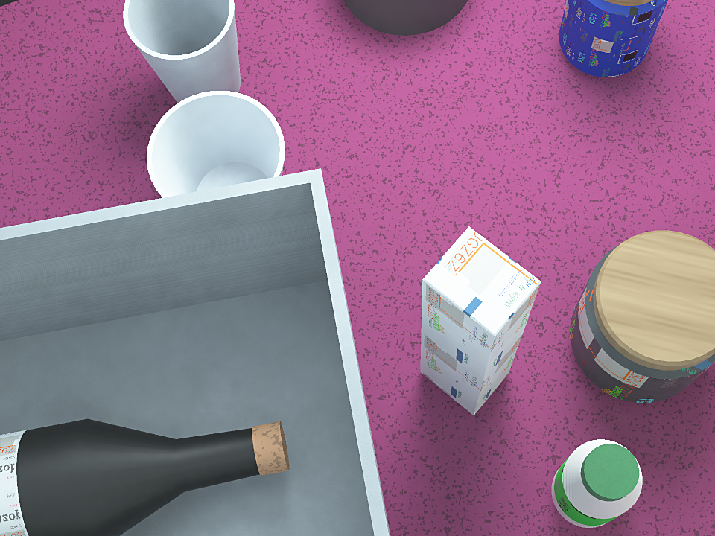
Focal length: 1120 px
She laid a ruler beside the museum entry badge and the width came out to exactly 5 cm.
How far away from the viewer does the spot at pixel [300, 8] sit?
about 82 cm

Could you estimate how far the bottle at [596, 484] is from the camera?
about 61 cm

